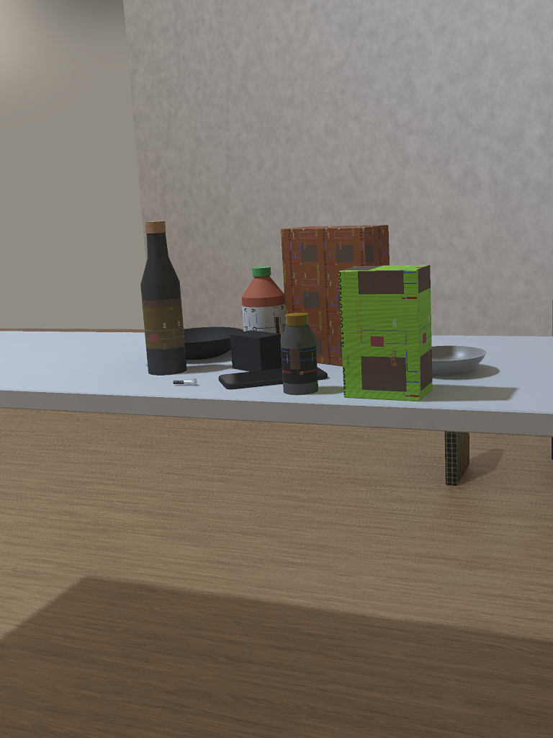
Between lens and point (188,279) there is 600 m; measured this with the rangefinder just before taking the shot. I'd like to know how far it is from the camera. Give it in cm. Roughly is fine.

600 m can't be right. It looks like about 600 centimetres.

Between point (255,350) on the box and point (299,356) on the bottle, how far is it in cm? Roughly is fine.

17 centimetres

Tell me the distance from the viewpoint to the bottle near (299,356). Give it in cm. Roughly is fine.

112 centimetres

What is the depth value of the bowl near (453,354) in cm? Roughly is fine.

126 centimetres

